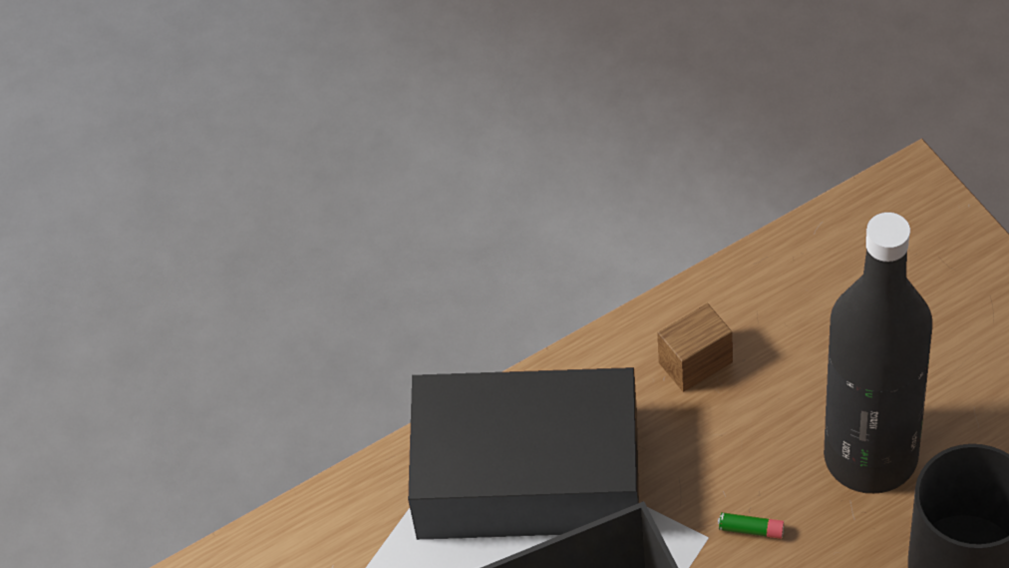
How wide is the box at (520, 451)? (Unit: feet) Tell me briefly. The box at (520, 451): about 0.6 feet.
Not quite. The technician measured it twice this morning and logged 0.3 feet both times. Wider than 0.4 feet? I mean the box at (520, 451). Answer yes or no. No
